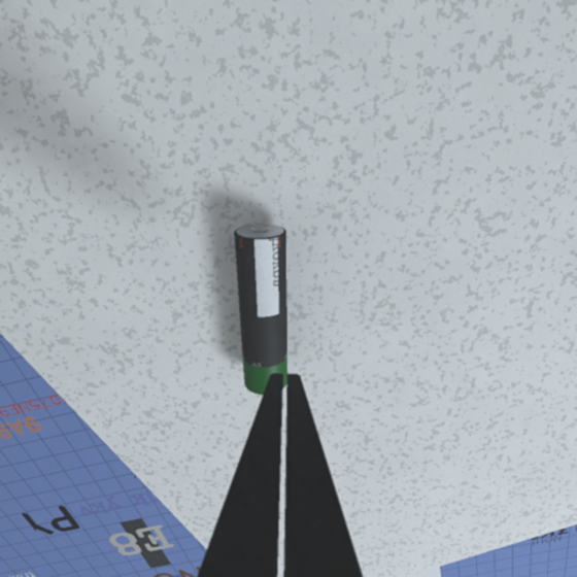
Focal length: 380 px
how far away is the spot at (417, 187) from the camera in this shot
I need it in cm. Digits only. 13.7
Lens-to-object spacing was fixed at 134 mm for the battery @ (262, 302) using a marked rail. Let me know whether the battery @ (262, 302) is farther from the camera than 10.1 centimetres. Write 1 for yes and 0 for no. 1
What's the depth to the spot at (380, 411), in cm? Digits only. 18.1
